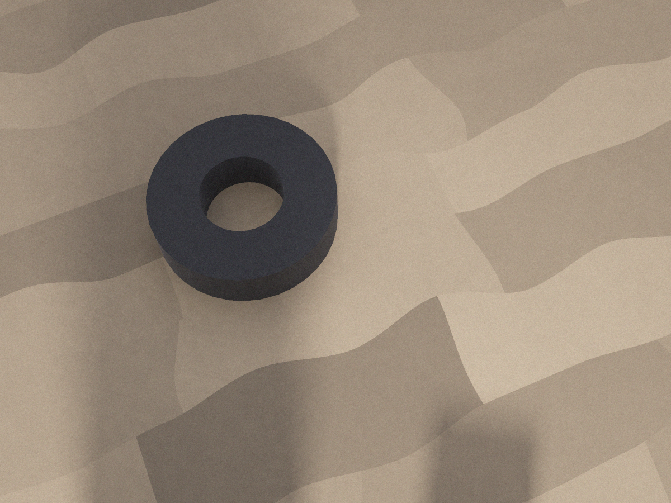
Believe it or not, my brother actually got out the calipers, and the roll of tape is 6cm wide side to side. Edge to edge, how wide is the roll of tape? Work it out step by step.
Actual size = 6.0 cm (from the question)
There's nothing to calculate: the width is 6.0 cm.
